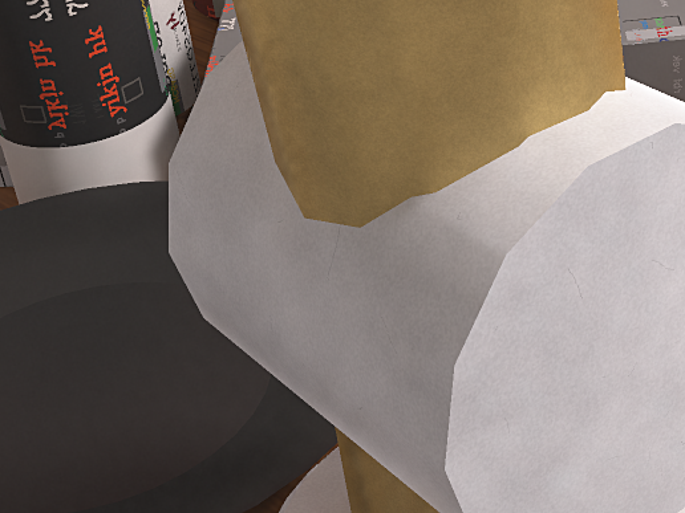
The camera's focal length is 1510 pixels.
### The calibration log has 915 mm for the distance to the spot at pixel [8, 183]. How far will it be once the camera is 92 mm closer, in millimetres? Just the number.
823

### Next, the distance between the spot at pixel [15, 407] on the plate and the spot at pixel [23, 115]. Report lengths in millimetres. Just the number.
184

